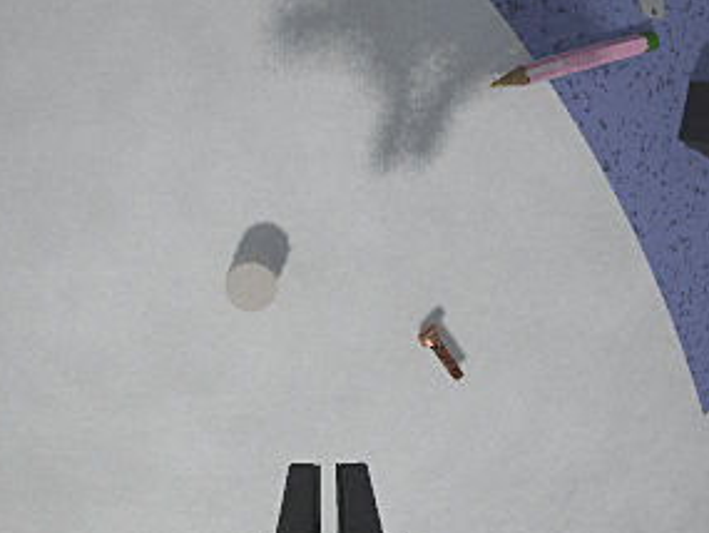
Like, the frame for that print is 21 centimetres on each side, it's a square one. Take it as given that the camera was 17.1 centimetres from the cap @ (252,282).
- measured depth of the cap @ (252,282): 17.1 centimetres
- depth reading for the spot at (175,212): 17.1 centimetres
